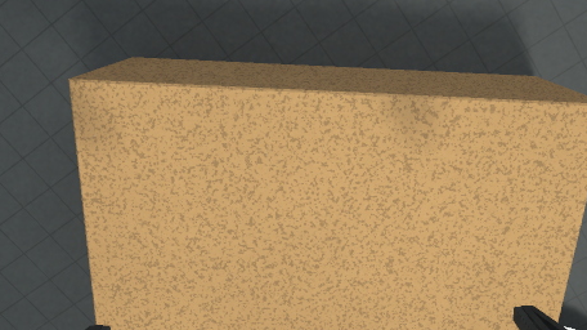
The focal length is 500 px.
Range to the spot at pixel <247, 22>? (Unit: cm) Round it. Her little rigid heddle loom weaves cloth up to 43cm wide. 23cm
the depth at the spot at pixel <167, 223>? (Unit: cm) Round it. 19cm
